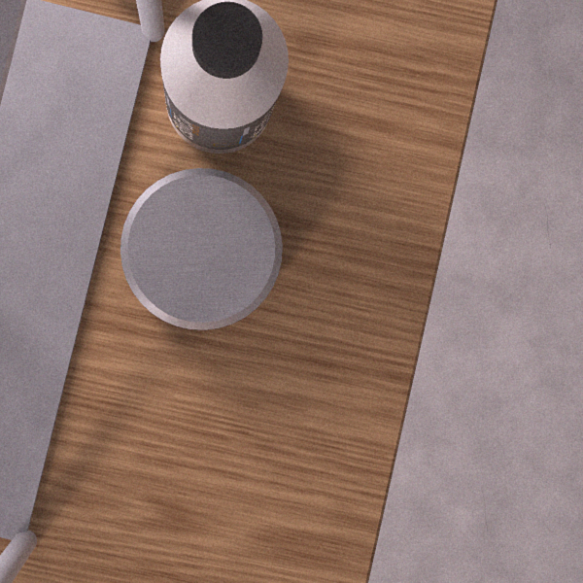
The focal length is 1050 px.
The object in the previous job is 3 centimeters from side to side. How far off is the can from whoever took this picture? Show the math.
True span ≈ 8.4 cm
Edges: (144, 192), (258, 305)
Span in pixels = √((258 - 144)² + (305 - 192)²) = 161 px
Distance = focal length · true span / span in pixels = 1050 · 8.4 / 161 = 54.8 cm
